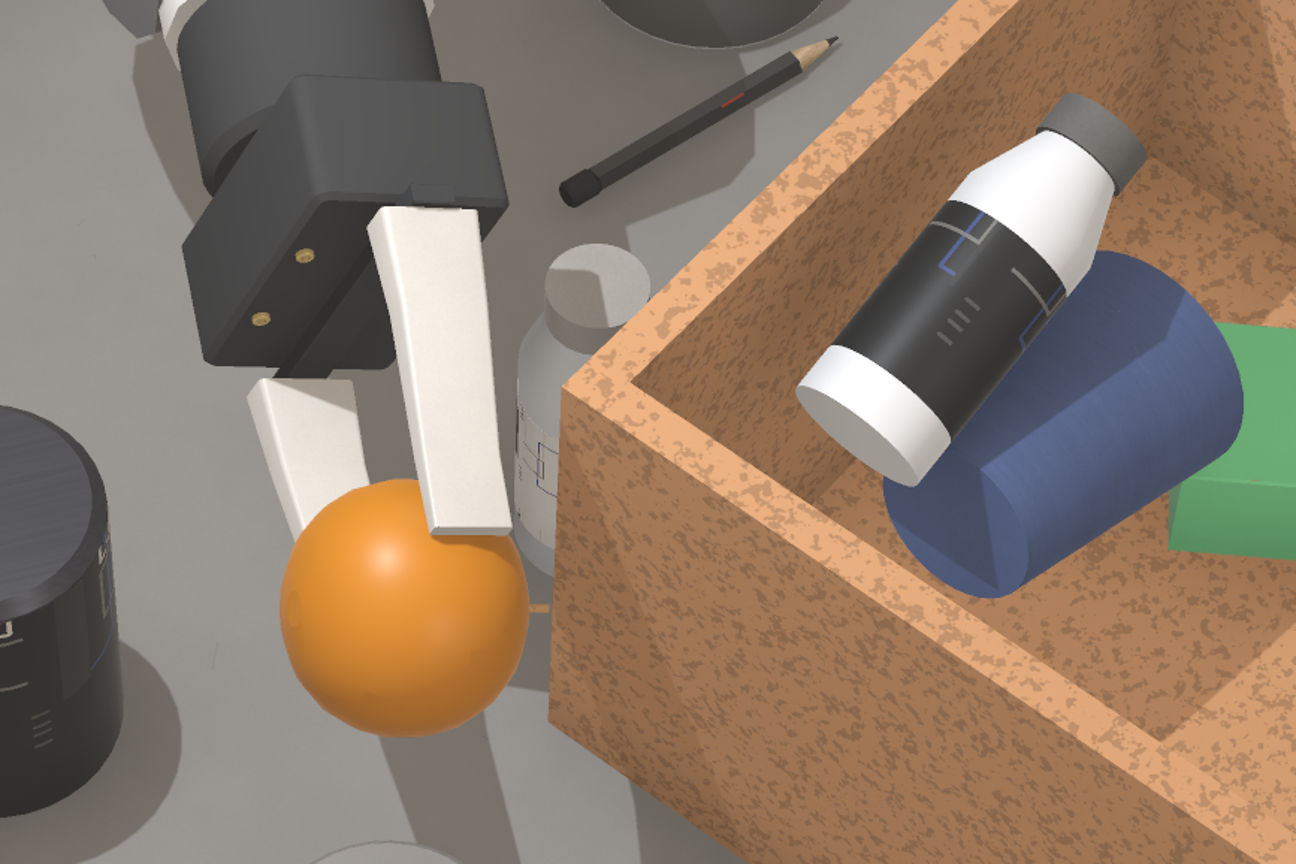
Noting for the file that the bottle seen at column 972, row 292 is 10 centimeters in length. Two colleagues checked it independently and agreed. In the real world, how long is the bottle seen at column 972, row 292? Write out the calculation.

Actual size ~ 10.0 cm, as given
So the length is 10.0 cm.
